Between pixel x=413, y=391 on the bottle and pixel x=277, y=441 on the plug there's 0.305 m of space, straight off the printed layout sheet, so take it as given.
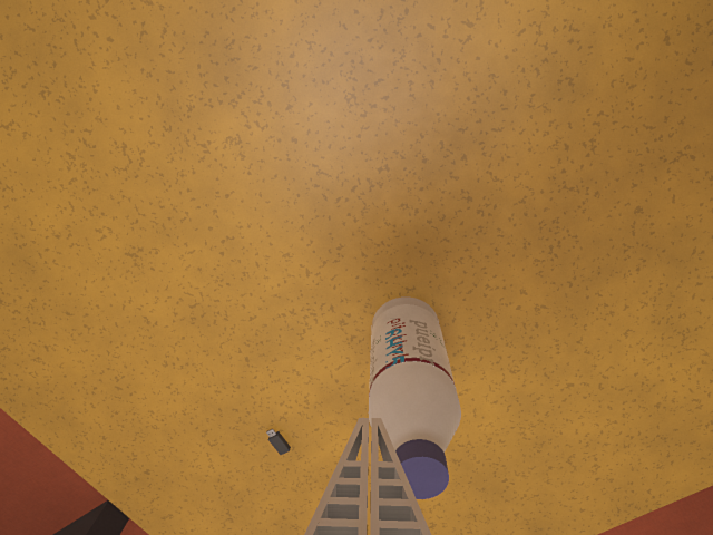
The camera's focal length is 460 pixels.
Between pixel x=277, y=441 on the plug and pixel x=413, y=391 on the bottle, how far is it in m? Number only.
0.305
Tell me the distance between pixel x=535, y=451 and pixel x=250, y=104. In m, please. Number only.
0.55
